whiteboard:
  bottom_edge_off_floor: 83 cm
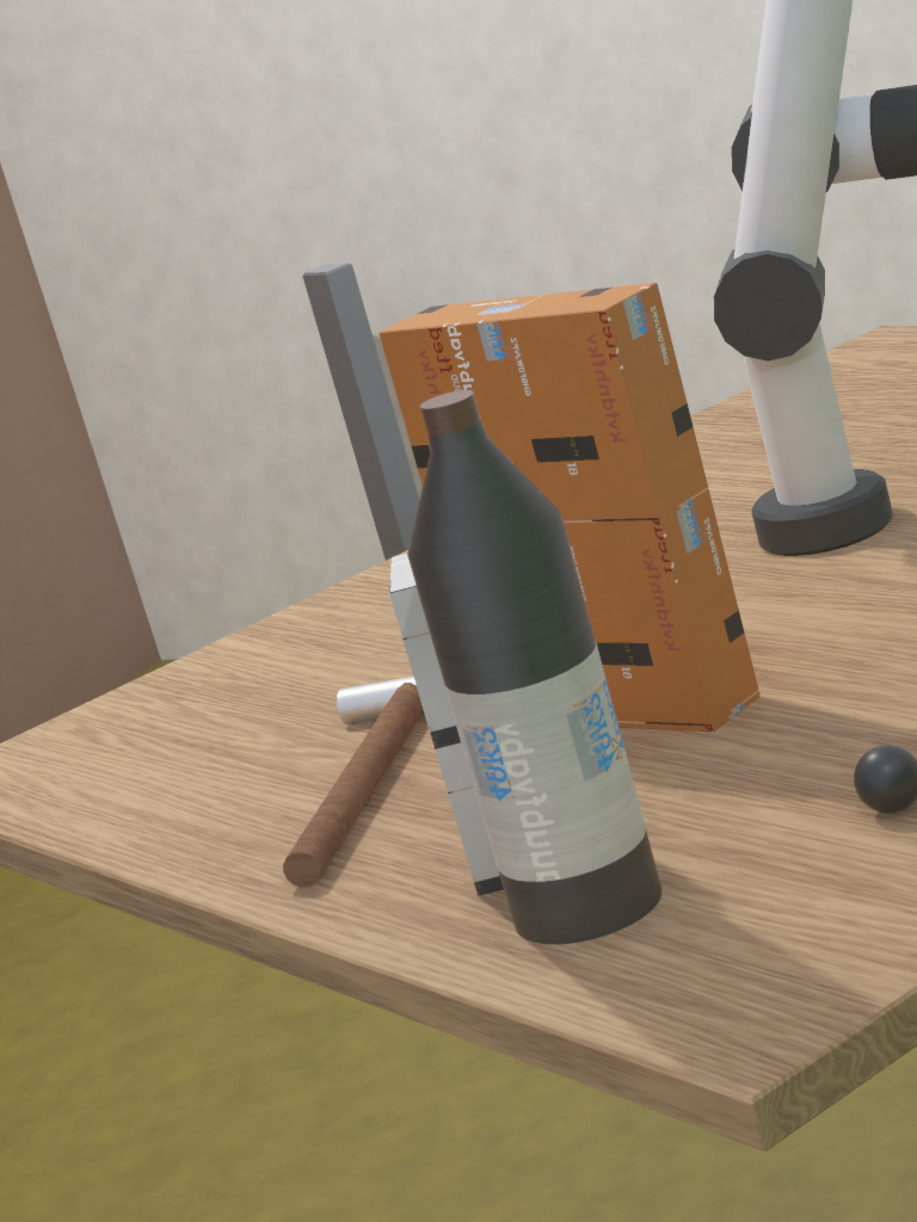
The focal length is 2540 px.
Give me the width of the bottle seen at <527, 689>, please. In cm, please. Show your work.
Distance ≈ 140.8 cm
Endpoints: (445, 687), (596, 644)
Apparent span = √((596 - 445)² + (687 - 644)²) = 157 px
Physical span = distance · apparent span / focal length = 140.8 · 157 / 2540 = 8.7 cm
